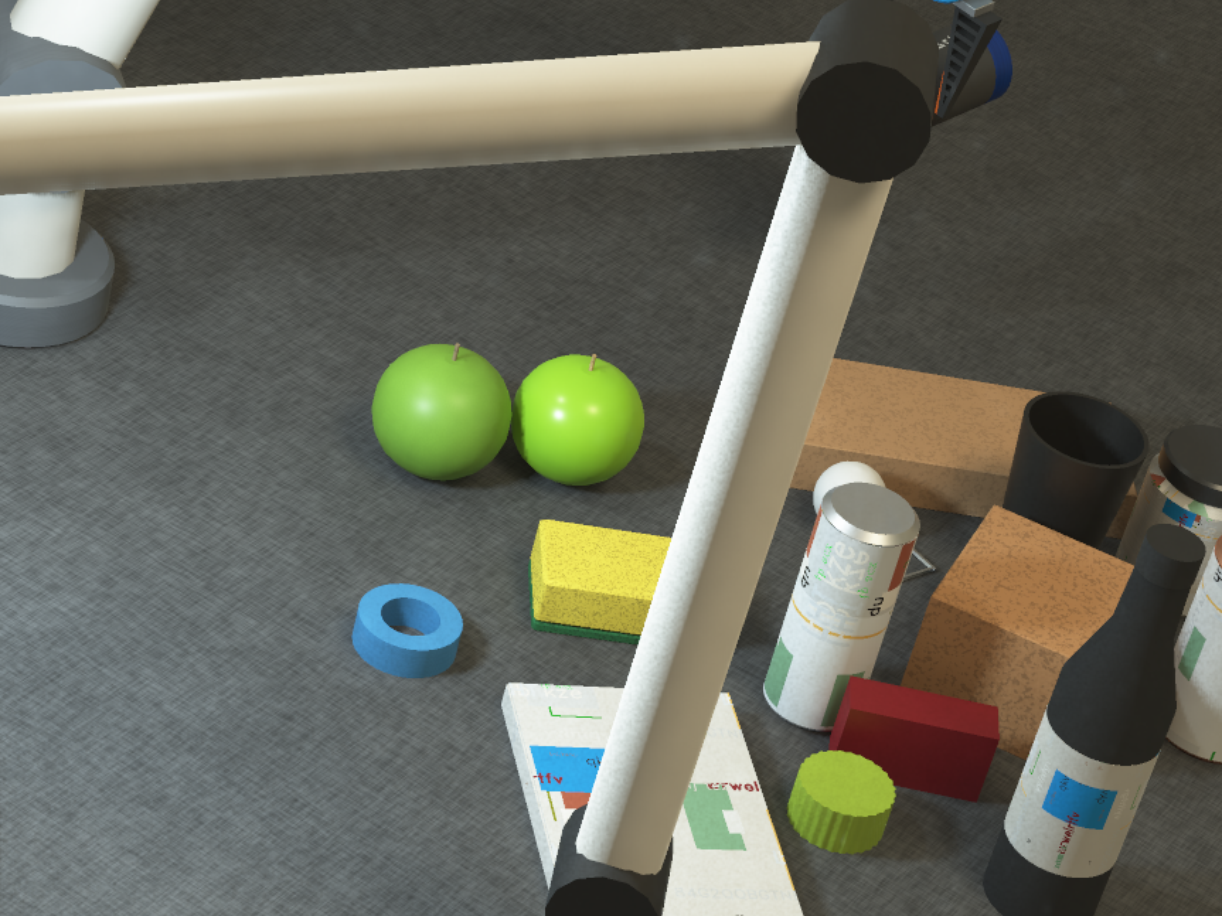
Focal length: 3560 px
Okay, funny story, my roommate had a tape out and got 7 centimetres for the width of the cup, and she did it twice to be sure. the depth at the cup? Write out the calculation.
True span ~ 7.0 cm, as given
Edges: (1019, 439), (1129, 487)
Span in pixels = sqrt((1129 - 1019)**2 + (487 - 439)**2) = 120 px
Depth = focal length * true span / span in pixels = 3560 * 7.0 / 120 = 207.7 cm
